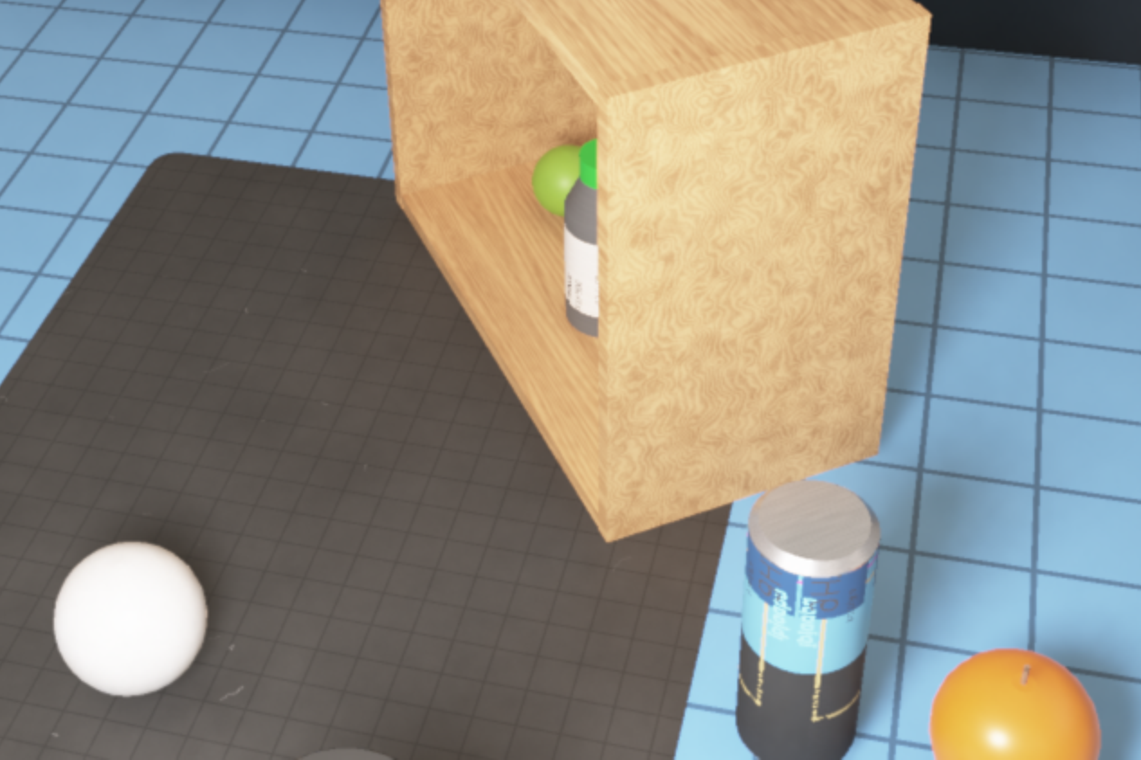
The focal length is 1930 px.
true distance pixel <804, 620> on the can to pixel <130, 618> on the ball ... 29 centimetres.
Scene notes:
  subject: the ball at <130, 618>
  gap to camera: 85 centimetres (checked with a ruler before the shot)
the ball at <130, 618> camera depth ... 85 centimetres.
